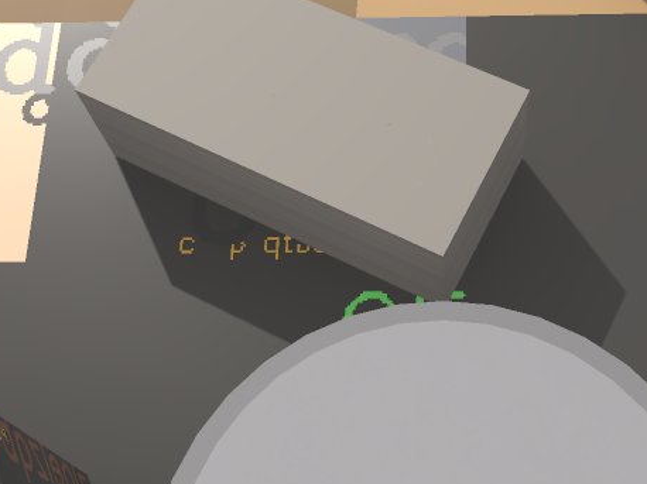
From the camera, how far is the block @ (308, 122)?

10.1 inches

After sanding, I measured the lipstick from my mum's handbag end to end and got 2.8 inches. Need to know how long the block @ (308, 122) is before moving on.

3.7 inches

